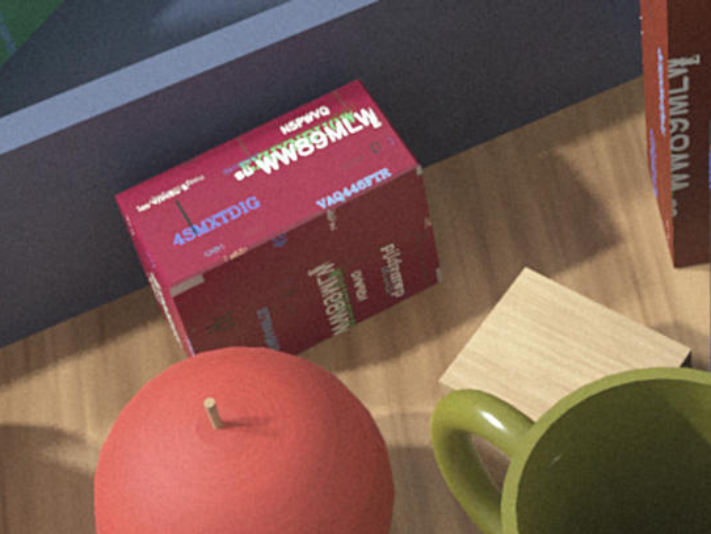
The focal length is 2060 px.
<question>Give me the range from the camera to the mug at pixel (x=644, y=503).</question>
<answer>489 mm, roughly.</answer>
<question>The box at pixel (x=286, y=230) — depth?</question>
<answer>Around 526 mm.</answer>
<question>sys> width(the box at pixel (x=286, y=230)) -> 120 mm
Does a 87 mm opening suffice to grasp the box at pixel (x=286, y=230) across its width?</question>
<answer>No</answer>
